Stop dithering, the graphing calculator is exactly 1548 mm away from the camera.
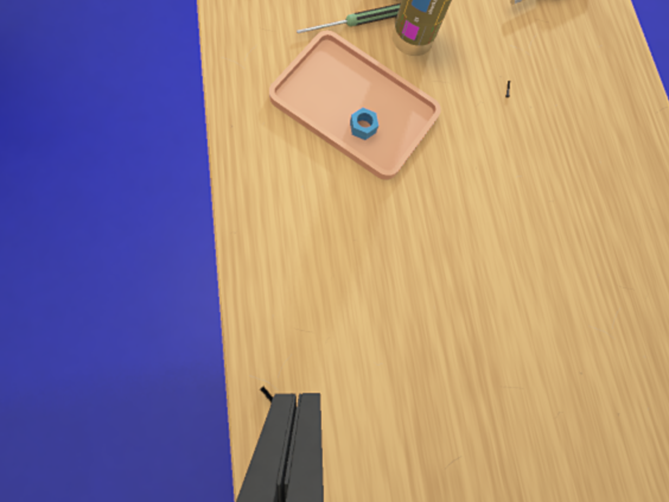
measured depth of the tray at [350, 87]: 445 mm
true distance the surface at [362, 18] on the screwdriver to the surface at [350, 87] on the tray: 83 mm
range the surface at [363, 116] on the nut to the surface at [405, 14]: 111 mm
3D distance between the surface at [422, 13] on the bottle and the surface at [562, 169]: 216 mm
